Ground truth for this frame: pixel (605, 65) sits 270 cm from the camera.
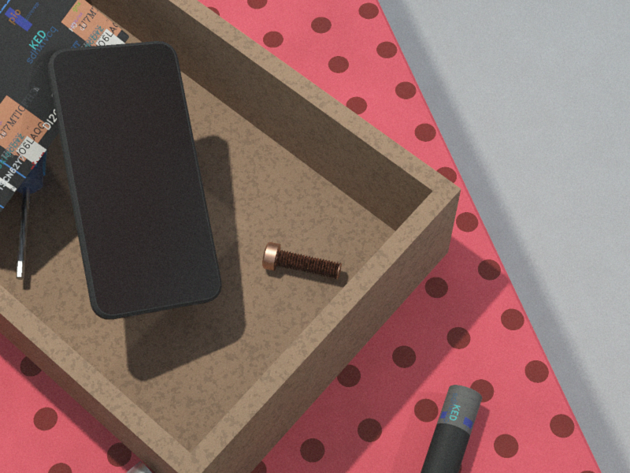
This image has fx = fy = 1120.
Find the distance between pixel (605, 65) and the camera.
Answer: 270 cm.
